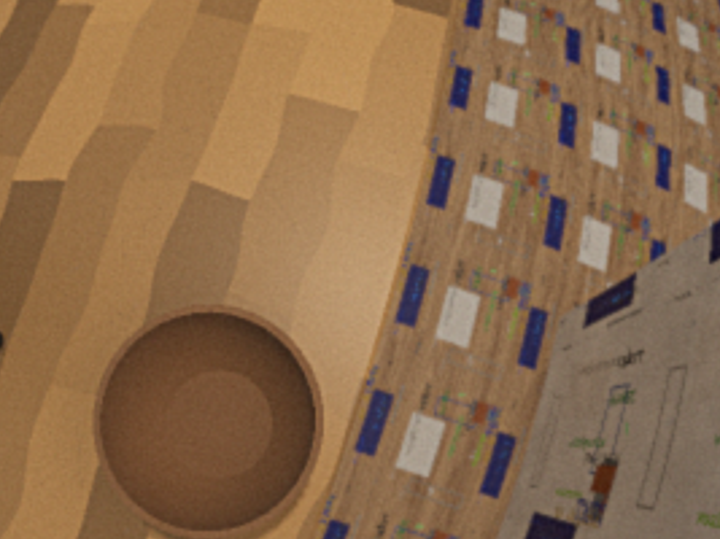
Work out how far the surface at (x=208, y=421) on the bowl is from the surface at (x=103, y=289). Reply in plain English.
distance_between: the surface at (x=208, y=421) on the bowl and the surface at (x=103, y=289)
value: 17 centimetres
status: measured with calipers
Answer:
A straight line from the surface at (x=208, y=421) on the bowl to the surface at (x=103, y=289) would be 17 centimetres long.
